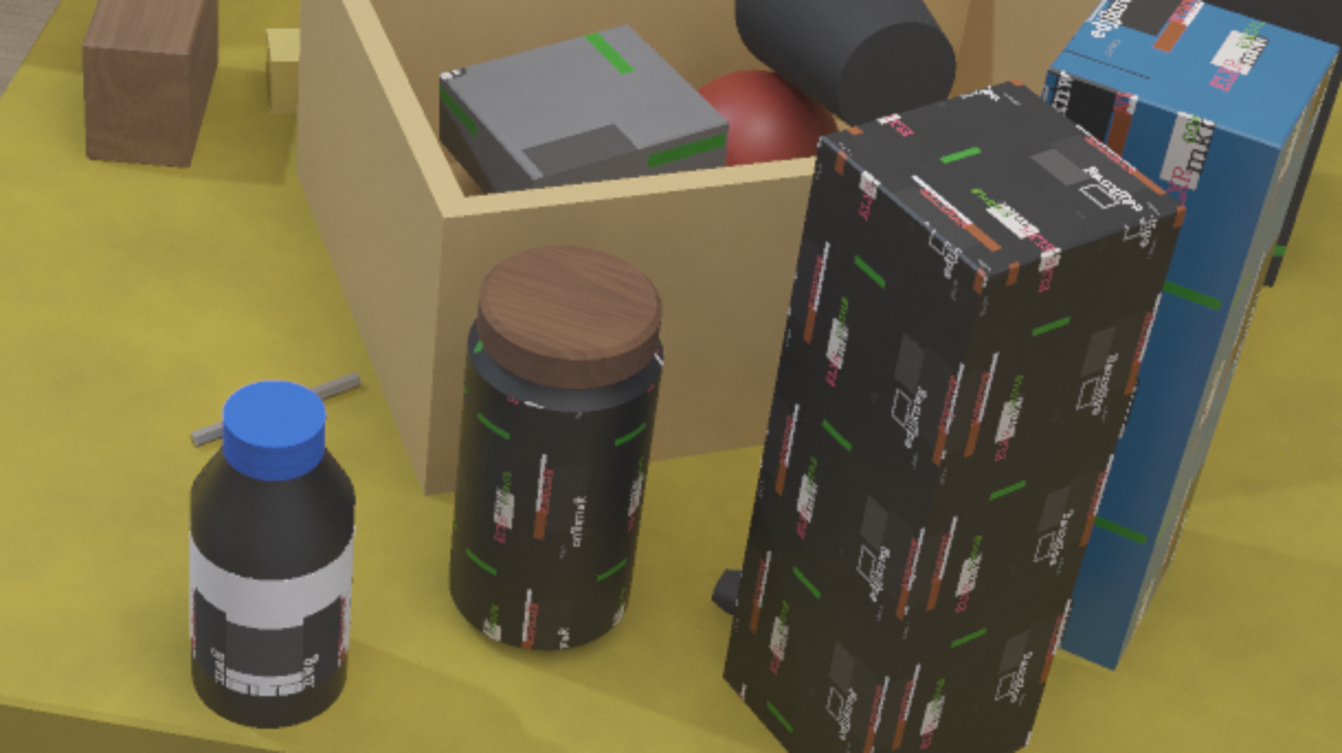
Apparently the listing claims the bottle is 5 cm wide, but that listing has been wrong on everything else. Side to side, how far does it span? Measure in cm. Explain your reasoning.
Distance from the camera ≈ 72.5 cm
Opposite edges: (189, 554), (352, 554)
Apparent span = 352 - 189 = 163 px
Focal length ≈ 2420 px
Actual span = distance from the camera * apparent span / focal length = 72.5 * 163 / 2420 = 4.9 cm
